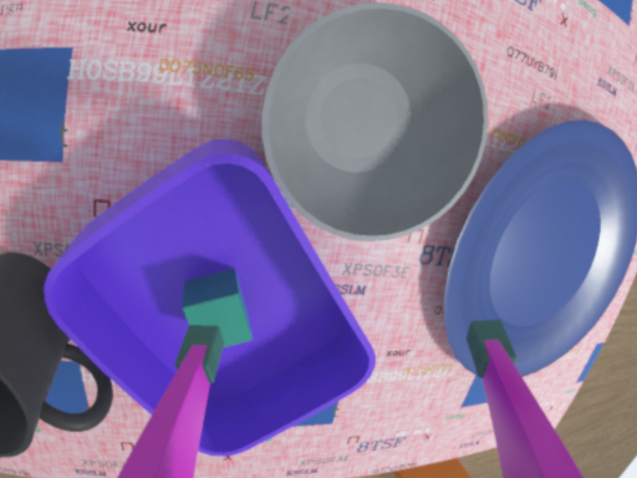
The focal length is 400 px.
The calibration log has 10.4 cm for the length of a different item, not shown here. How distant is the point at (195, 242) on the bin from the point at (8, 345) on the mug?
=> about 11.8 cm
